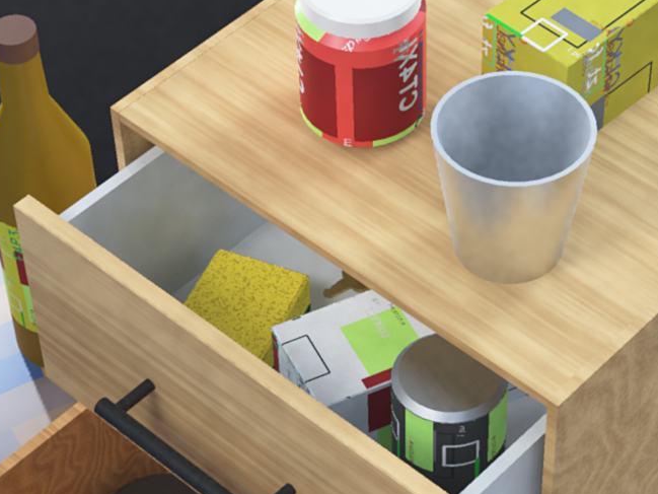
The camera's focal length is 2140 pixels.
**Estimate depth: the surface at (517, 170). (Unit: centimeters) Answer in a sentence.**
The distance between the lens and the surface at (517, 170) is 120.9 cm.

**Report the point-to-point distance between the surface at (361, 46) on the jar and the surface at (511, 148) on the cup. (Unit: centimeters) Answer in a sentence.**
The 3D distance between the surface at (361, 46) on the jar and the surface at (511, 148) on the cup comes to 10.2 cm.

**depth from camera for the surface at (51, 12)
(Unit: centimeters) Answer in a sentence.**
Measured from the camera, the surface at (51, 12) is 193.1 cm away.

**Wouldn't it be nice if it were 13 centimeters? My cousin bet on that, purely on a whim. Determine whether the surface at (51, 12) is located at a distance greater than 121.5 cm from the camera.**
Yes.

